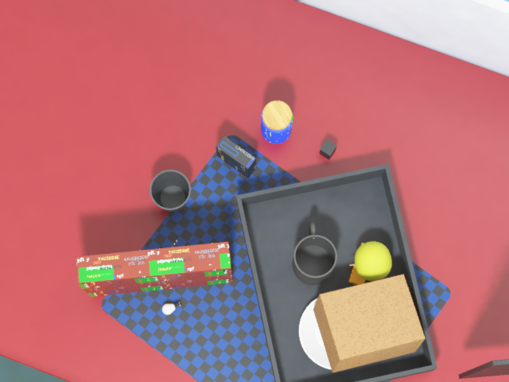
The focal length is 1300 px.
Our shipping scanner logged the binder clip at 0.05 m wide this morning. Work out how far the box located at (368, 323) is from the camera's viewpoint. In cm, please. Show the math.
Real size ≈ 18.1 cm
Edges: (321, 334), (415, 311)
Size in pixels = √((415 - 321)² + (334 - 311)²) = 97 px
Depth = focal length · real size / size in pixels = 1300 · 18.1 / 97 = 242.6 cm
